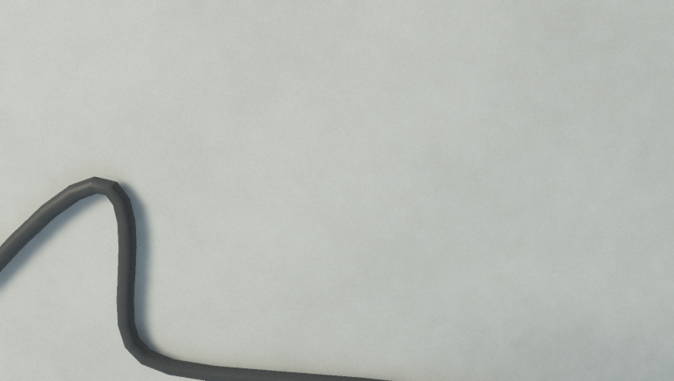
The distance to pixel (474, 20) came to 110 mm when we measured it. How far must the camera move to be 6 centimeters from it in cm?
5
